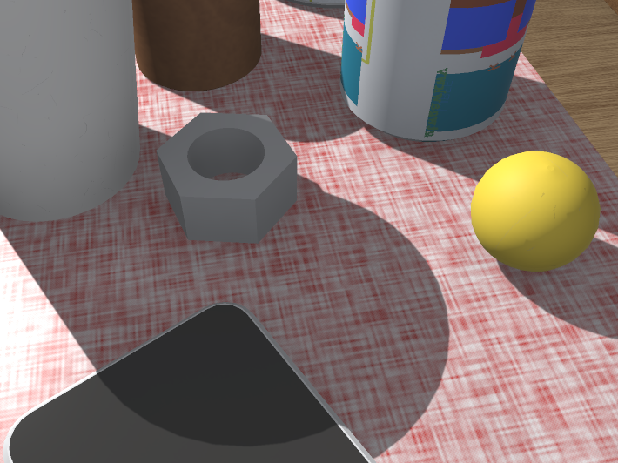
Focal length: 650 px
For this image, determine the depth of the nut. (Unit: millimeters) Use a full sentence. Measured from the camera, the nut is 220 millimetres away.
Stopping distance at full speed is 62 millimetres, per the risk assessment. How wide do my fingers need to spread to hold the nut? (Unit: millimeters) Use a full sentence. Measured across, the nut comes to 42 millimetres.
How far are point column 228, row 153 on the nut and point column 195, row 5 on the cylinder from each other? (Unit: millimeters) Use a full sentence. Point column 228, row 153 on the nut and point column 195, row 5 on the cylinder are 55 millimetres apart.
